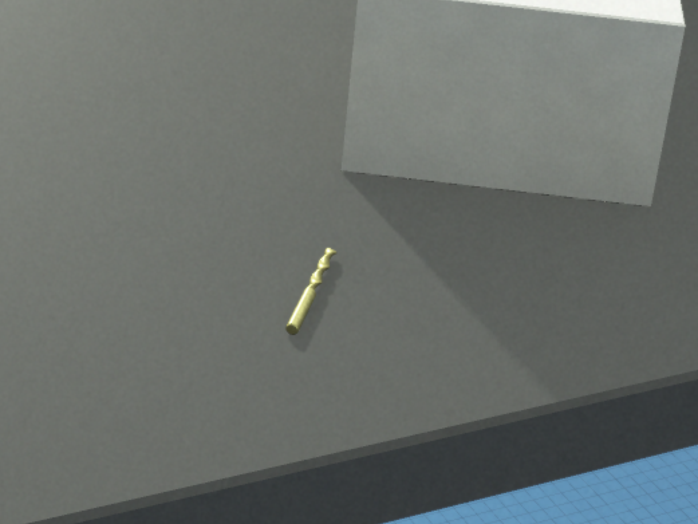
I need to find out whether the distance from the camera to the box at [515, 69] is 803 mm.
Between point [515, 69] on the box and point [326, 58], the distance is 131 mm.
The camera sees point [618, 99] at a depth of 657 mm.
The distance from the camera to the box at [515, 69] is 654 mm.
